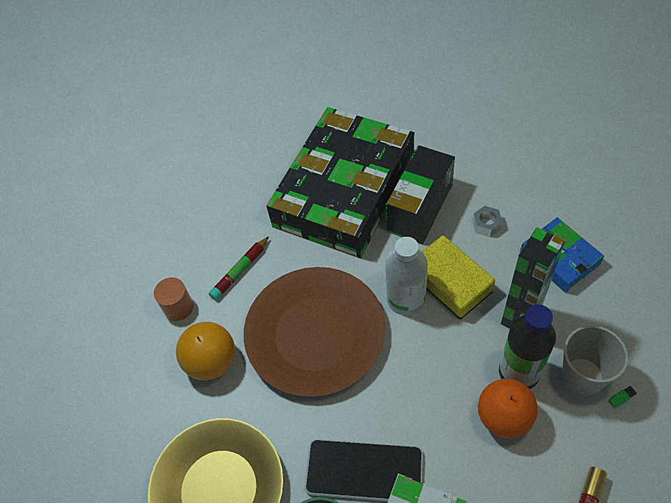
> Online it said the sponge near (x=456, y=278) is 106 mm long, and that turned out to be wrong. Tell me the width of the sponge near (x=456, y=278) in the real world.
75 mm.
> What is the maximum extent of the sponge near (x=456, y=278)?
109 mm.
